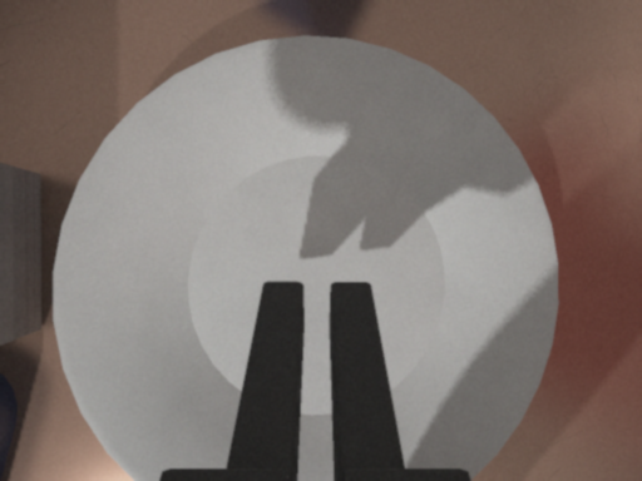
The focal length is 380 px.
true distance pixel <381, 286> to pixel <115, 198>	0.107 metres.
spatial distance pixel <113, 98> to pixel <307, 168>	0.081 metres.
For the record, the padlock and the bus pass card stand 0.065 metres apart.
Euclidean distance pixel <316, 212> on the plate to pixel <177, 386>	0.086 metres.
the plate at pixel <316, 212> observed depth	0.156 metres.
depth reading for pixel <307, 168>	0.155 metres.
